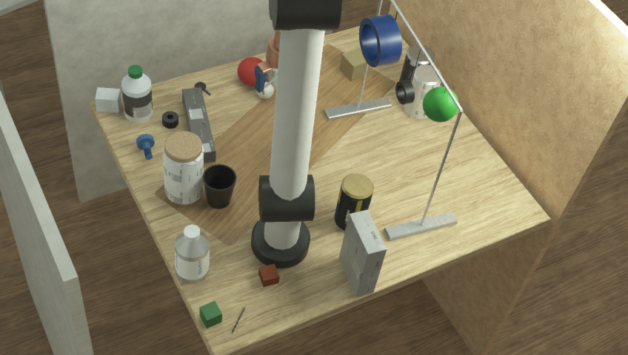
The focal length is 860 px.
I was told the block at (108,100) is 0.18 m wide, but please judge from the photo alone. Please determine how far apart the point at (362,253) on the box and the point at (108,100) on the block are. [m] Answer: 0.69
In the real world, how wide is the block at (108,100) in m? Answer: 0.06
